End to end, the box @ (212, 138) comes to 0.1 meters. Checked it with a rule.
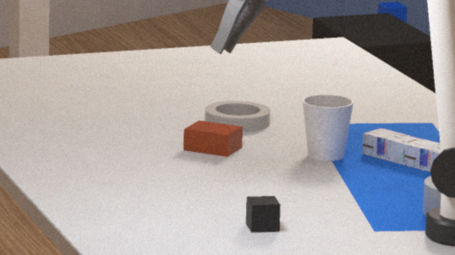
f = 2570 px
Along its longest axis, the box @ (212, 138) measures 0.1 meters.
